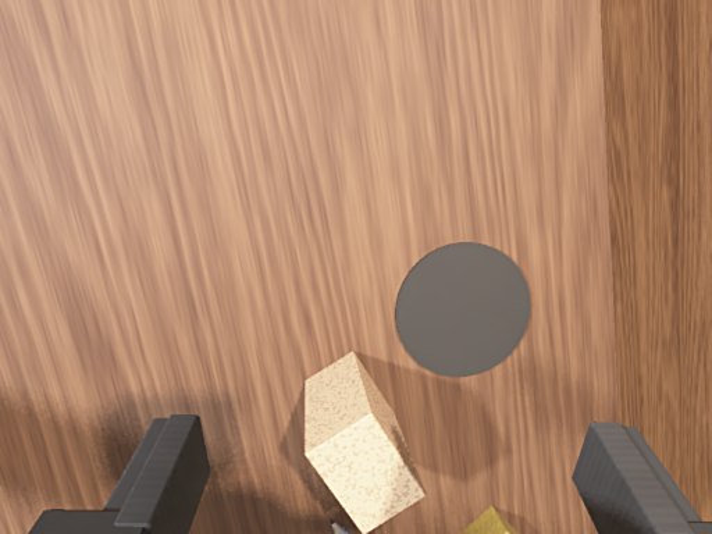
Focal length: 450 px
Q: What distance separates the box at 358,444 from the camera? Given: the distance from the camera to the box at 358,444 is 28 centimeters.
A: 28 centimeters
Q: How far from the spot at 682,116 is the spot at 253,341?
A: ~153 centimeters
